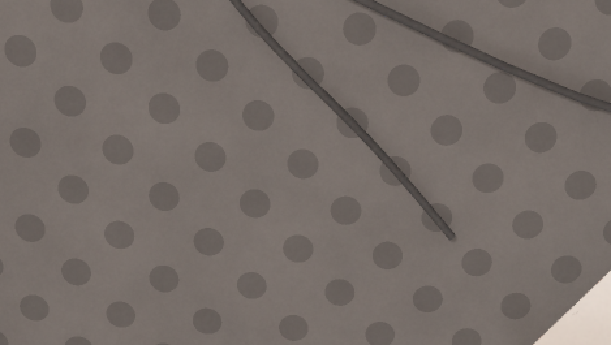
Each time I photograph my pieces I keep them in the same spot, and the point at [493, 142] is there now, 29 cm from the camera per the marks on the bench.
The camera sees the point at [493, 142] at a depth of 29 cm.
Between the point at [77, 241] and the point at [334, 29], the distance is 14.4 cm.
